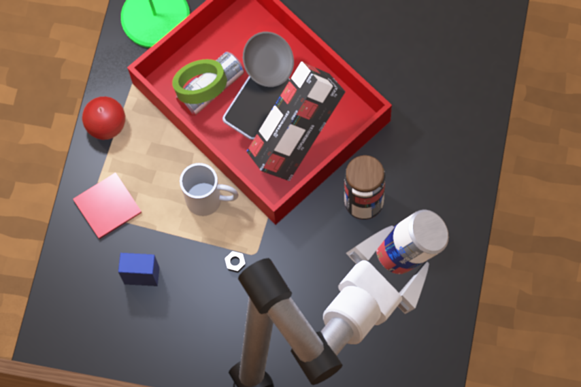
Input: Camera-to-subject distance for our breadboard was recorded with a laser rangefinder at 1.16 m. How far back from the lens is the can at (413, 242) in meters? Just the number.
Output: 2.3
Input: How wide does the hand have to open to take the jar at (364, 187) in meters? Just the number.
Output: 0.07
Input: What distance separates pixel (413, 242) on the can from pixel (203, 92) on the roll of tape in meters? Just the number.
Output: 0.59
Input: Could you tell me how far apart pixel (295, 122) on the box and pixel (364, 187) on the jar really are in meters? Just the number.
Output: 0.18
